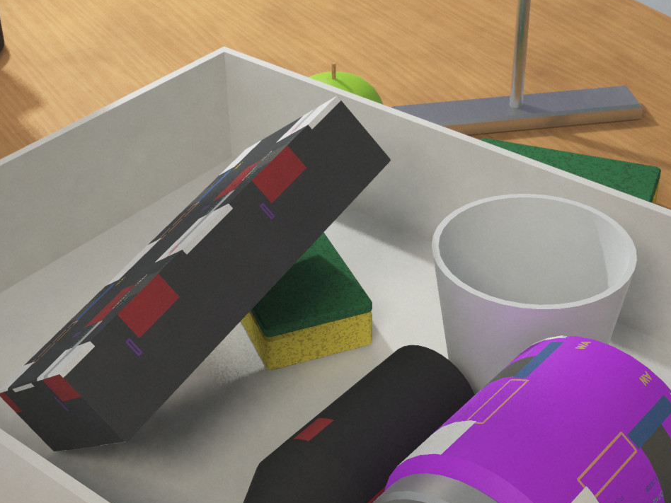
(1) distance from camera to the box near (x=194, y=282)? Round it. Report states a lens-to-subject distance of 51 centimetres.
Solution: 51 centimetres.
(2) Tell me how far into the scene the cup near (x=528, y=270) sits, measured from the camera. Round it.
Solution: Approx. 59 centimetres.
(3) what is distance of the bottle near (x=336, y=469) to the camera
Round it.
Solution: Approx. 49 centimetres.
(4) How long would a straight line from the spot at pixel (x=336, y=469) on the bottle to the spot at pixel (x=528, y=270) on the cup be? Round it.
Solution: Approx. 16 centimetres.
